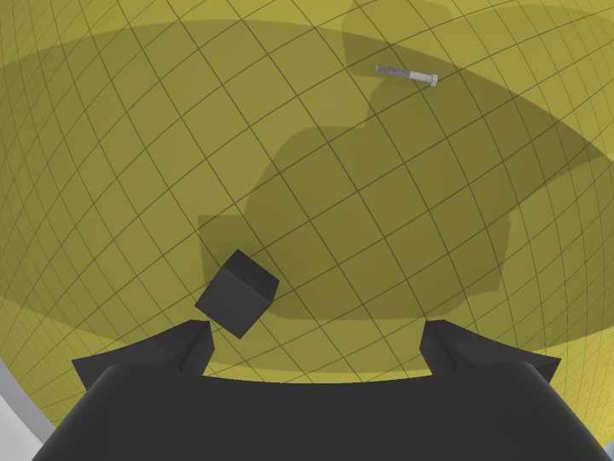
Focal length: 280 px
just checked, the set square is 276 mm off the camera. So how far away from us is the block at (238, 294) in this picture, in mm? 90
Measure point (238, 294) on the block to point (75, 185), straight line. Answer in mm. 105
